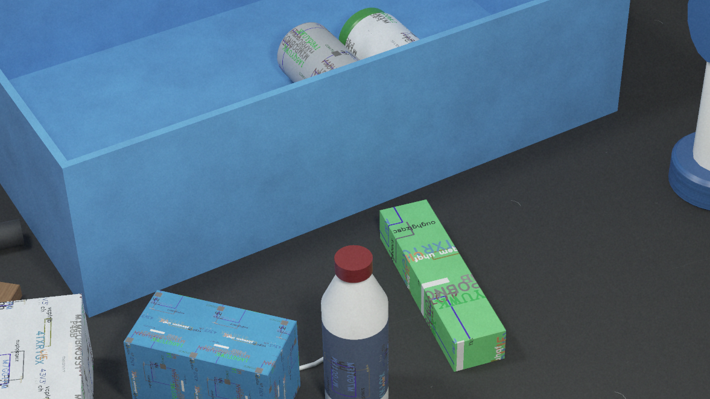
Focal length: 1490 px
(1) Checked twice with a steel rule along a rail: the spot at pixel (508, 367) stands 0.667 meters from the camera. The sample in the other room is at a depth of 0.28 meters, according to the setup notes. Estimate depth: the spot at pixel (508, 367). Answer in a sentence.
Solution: Along the camera's viewing axis, the spot at pixel (508, 367) is 0.667 meters out.
